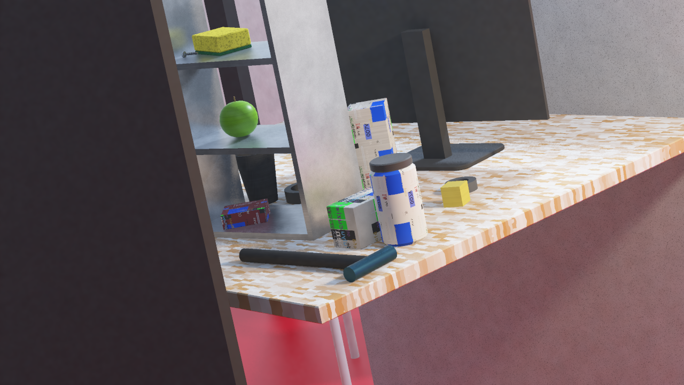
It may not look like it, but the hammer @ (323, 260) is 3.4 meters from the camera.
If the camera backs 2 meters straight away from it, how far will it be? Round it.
5.4 meters
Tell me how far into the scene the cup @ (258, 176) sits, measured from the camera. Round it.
4 meters
